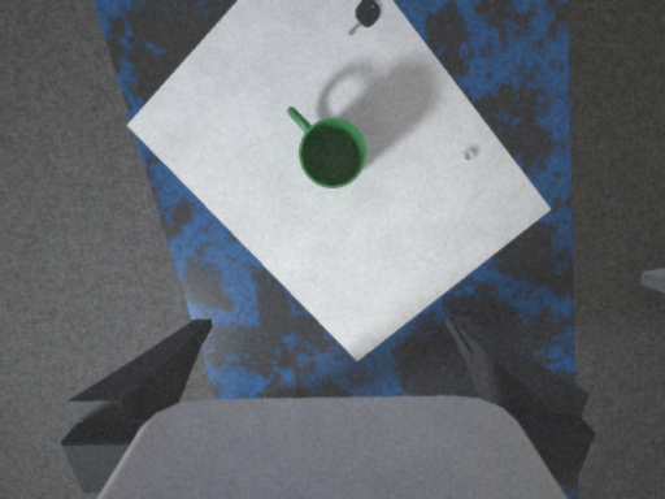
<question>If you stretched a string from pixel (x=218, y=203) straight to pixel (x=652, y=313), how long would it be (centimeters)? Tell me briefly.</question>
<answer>My estimate is 178.1 cm.</answer>
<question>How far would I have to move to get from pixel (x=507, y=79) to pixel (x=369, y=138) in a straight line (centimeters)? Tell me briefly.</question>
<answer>18.1 cm</answer>
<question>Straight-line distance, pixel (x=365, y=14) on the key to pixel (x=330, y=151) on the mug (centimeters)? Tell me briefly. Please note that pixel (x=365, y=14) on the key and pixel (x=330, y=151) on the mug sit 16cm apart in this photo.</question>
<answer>No need to estimate: it's 16 cm.</answer>
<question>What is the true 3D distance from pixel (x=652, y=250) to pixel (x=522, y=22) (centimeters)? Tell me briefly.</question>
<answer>I get 140.6 cm.</answer>
